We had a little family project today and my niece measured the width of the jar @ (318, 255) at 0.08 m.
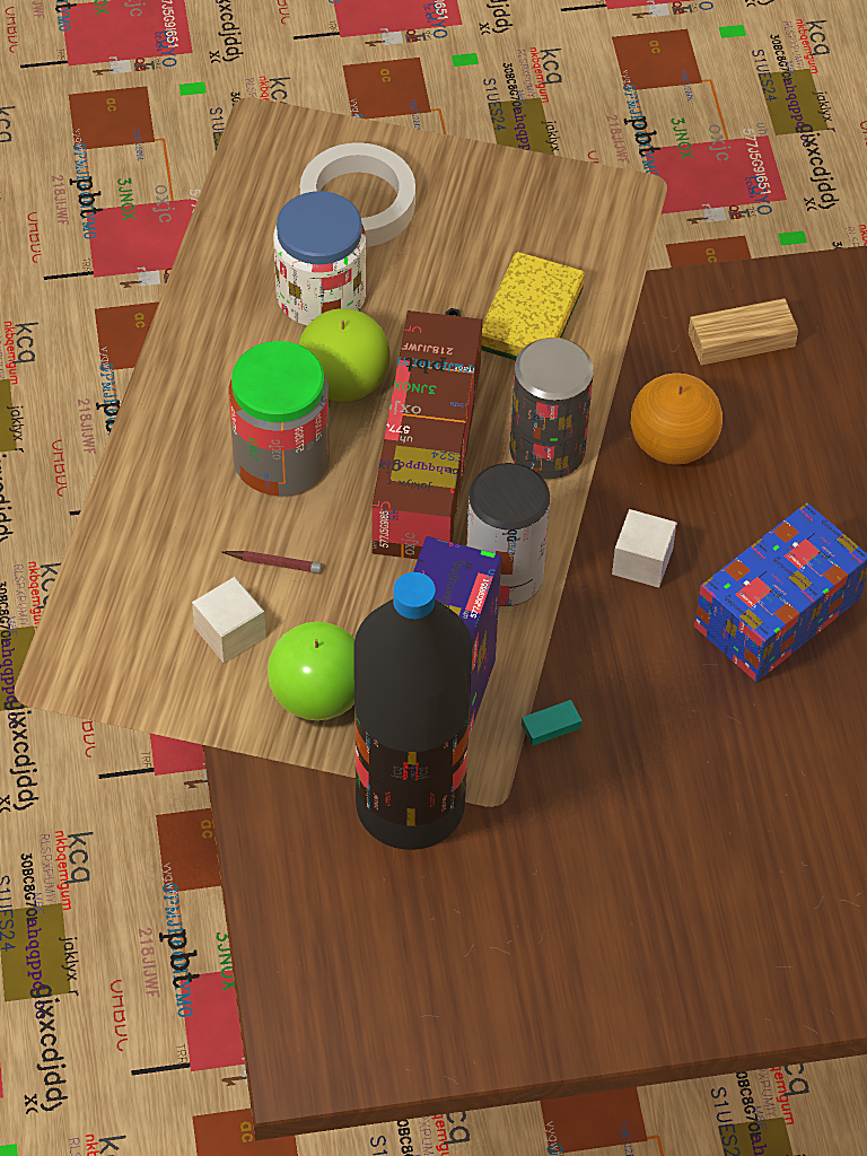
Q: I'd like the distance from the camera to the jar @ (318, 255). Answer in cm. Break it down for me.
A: True span ~ 8.0 cm (from the question)
Edges: (274, 259), (364, 255)
Apparent span = sqrt((364 - 274)**2 + (259 - 255)**2) = 90 px
Focal length ~ 2970 px
Depth = focal length * true span / apparent span = 2970 * 8.0 / 90 = 264.0 cm
